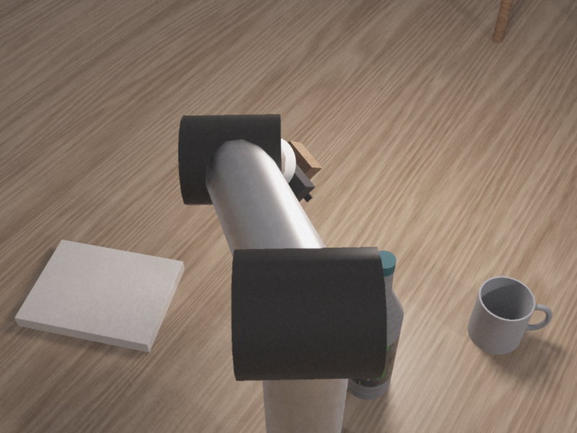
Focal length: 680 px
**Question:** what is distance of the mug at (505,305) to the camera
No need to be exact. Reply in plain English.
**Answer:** The z-distance from the camera to the mug at (505,305) is 1.16 m.

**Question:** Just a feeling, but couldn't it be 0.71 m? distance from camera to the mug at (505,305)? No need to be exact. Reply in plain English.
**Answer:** The depth of the mug at (505,305) is 1.16 m.

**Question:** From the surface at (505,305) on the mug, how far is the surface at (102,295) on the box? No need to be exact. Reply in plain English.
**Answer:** Between the surface at (505,305) on the mug and the surface at (102,295) on the box, the distance is 0.69 m.

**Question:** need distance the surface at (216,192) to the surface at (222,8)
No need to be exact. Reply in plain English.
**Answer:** Taking depth into account, the surface at (216,192) and the surface at (222,8) are 1.29 m apart.

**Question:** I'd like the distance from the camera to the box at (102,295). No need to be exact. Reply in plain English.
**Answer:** The box at (102,295) is at a depth of 1.18 m.

